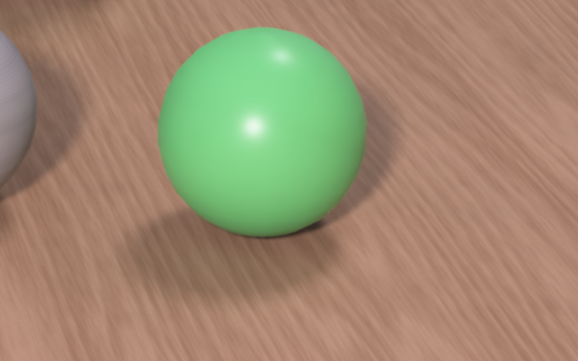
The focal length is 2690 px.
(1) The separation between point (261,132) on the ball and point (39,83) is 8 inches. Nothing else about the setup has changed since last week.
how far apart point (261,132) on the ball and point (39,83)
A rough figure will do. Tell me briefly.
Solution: 8 inches, going by the figure you gave.
